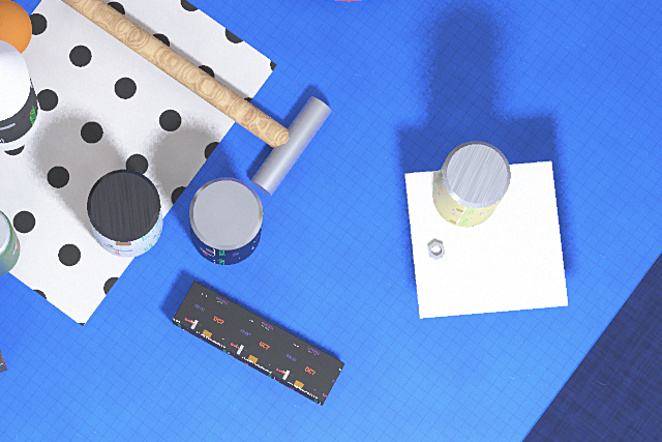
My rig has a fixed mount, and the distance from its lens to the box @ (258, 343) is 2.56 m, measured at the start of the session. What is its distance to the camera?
2.56 m.
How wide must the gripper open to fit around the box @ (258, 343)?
0.05 m.
